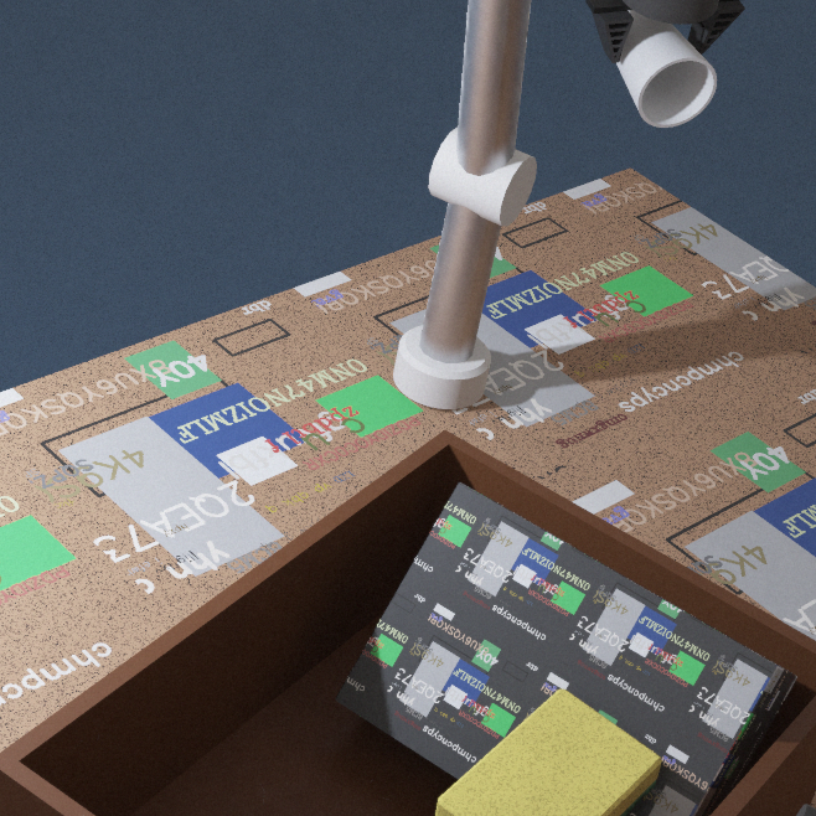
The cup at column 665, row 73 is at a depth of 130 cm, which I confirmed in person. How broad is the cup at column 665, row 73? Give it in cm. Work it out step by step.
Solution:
Depth: about 130.0 cm, as given
Edges: (631, 93), (686, 41)
Size in pixels = sqrt((686 - 631)^2 + (93 - 41)^2) = 76 px
Focal length: about 2150 px
Actual size = depth * size in pixels / focal length = 130.0 * 76 / 2150 = 4.6 cm
